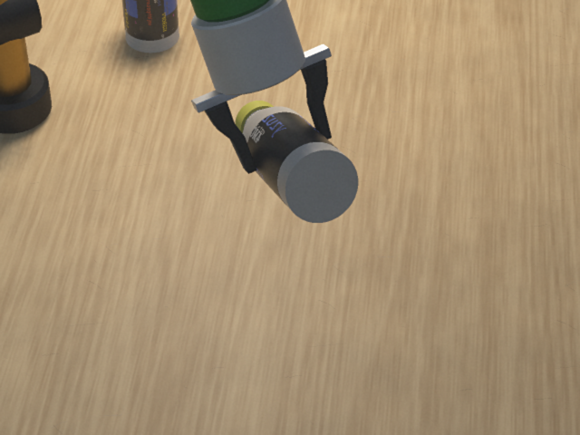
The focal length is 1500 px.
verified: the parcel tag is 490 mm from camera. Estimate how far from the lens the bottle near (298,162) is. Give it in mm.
854 mm
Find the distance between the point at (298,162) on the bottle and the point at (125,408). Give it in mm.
383 mm
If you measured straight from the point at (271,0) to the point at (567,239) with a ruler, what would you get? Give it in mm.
522 mm
